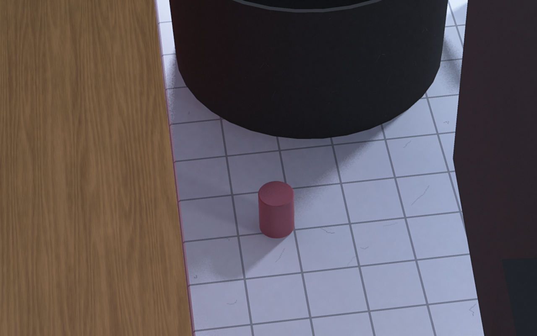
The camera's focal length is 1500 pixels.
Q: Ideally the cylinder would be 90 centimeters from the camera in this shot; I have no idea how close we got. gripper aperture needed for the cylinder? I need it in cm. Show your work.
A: Depth ≈ 94.8 cm
Edge pixels: (258, 210), (294, 209)
Apparent size = √((294 - 258)² + (210 - 209)²) = 36 px
Physical size = depth · apparent size / focal length = 94.8 · 36 / 1500 = 2.3 cm
